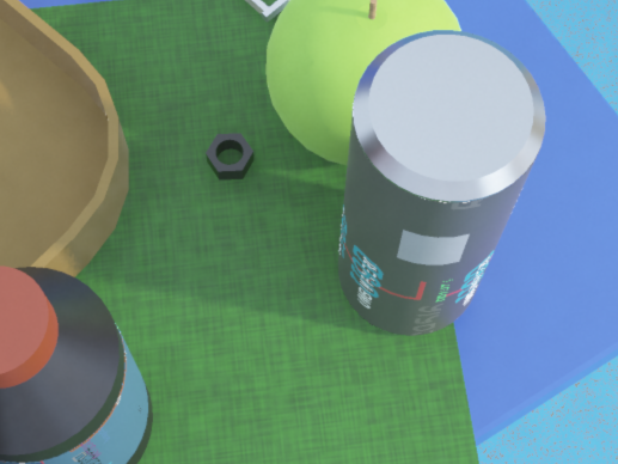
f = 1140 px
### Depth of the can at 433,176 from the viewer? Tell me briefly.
30.2 cm, roughly.

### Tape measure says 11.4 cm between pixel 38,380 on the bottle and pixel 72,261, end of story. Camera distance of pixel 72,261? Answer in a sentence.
That's 41.9 cm.

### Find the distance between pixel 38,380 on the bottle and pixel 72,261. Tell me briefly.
Based on your figure, 11.4 cm.

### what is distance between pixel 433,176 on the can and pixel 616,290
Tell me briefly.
15.9 cm

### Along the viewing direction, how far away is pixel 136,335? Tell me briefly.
Depth: 42.3 cm.

